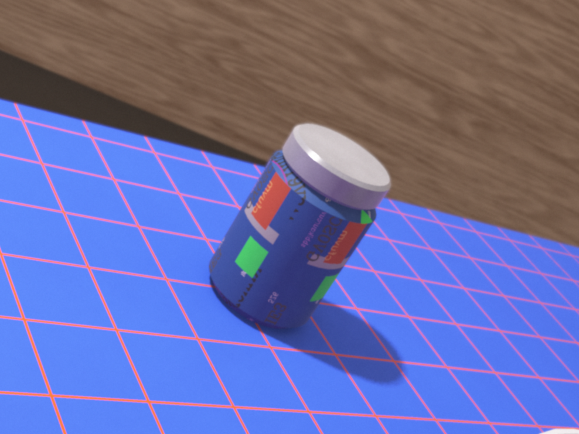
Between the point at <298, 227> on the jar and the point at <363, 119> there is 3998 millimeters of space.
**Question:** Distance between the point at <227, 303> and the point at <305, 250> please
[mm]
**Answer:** 75

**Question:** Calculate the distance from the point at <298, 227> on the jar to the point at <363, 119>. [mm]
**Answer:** 3998

